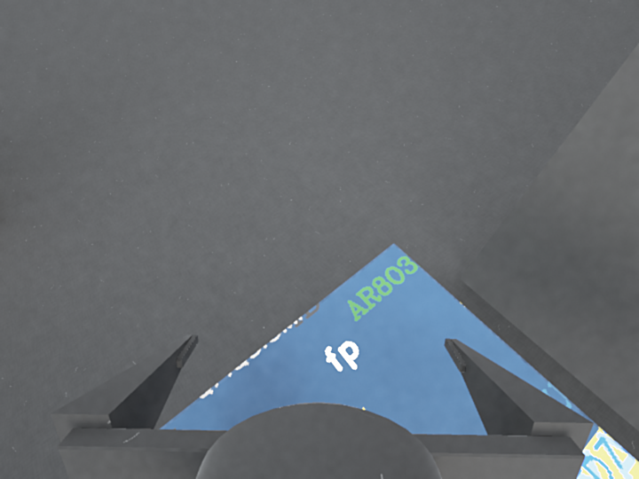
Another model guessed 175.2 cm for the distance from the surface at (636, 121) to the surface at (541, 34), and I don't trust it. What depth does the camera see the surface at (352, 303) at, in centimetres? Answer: 17.4 cm
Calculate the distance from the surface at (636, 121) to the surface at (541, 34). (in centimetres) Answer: 144.9 cm
